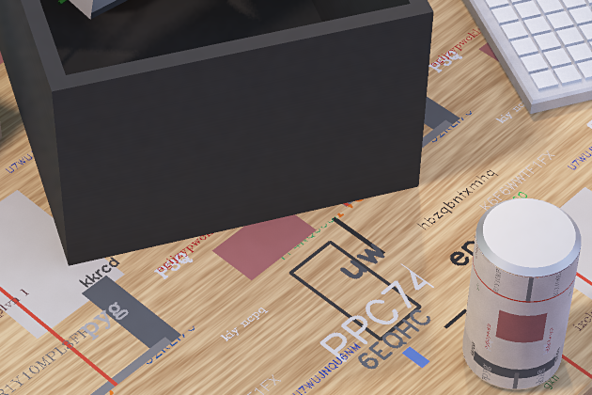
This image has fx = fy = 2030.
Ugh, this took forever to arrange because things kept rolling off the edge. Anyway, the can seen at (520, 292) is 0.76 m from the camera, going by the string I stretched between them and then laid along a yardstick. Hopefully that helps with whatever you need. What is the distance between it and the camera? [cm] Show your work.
Distance from the camera ≈ 76.0 cm (from the question)
No estimate is needed, so the answer is 76.0 cm.
